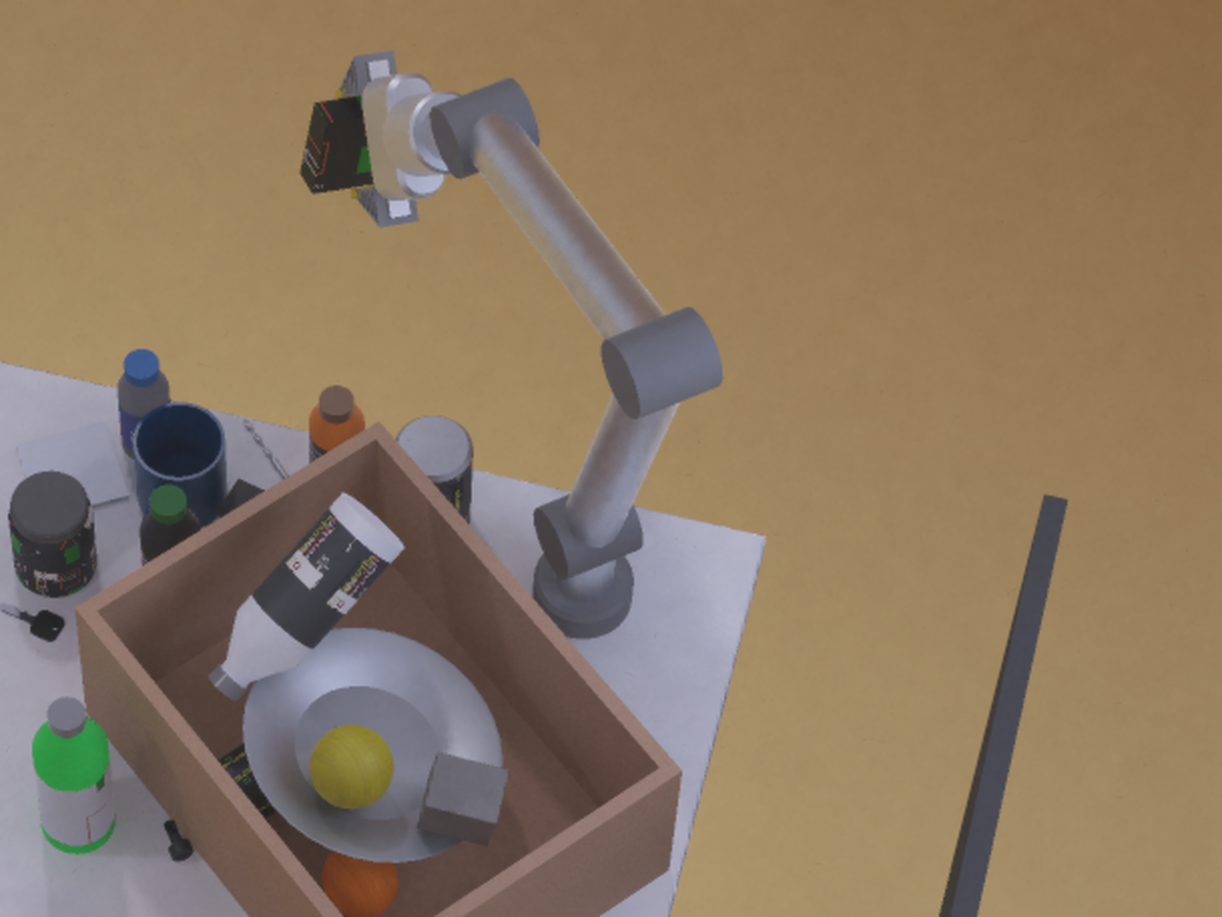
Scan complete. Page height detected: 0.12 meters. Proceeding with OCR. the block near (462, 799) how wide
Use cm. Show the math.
Depth: about 351.0 cm
Edge pixels: (427, 789), (499, 808)
Apparent size = sqrt((499 - 427)^2 + (808 - 789)^2) = 74 px
Focal length: about 4480 px
Physical size = depth * apparent size / focal length = 351.0 * 74 / 4480 = 5.8 cm
